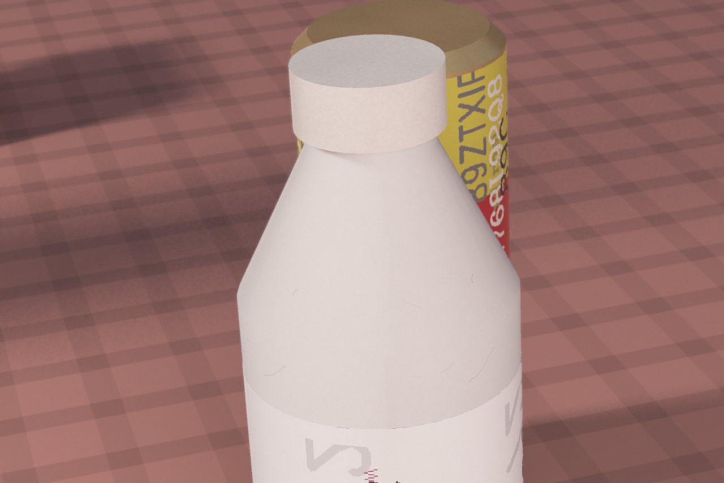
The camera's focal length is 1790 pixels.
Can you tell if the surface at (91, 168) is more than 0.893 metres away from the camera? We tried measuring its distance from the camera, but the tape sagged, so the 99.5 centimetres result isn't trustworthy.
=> no
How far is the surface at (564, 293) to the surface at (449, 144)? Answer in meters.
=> I'd say 0.182 metres.
